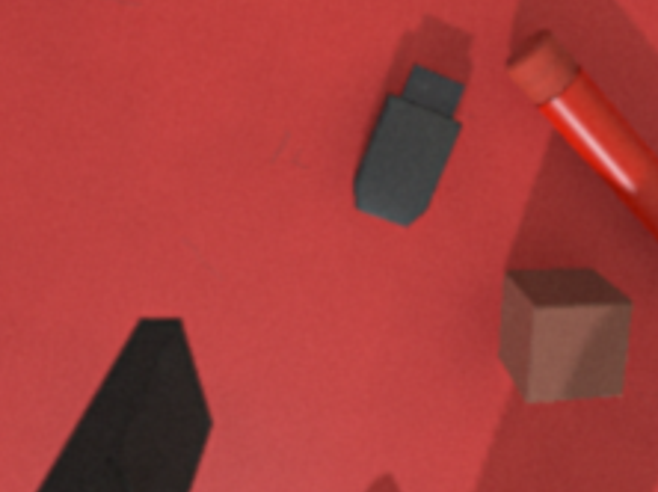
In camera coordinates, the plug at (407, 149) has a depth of 6.4 in.
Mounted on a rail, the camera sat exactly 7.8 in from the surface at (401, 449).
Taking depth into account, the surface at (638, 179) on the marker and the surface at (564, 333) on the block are 1.8 in apart.
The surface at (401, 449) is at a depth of 7.8 in.
